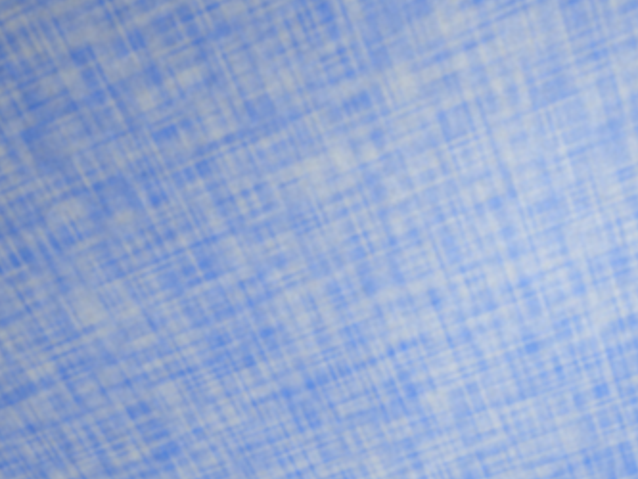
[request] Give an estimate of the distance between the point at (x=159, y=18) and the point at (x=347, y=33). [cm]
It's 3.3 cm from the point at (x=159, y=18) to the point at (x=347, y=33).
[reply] 3.3 cm
